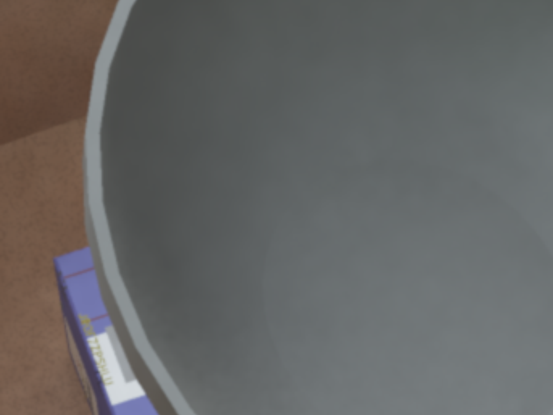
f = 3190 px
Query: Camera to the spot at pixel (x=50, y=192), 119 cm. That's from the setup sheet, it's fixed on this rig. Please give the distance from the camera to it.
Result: 119 cm, as you mentioned.
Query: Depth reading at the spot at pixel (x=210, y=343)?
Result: 93.5 cm.
